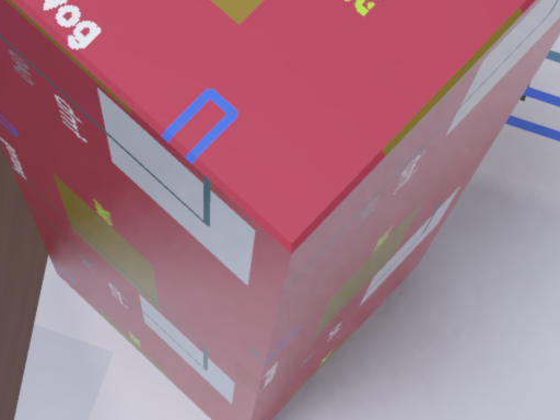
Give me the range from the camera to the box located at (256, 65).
Approximately 0.182 m.
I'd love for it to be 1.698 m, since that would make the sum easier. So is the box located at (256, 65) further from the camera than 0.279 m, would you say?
no
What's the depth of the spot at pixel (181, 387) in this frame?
Its depth is about 0.383 m.
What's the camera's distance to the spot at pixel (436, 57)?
Roughly 0.184 m from the viewpoint.
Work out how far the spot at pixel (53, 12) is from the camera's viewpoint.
Roughly 0.183 m.
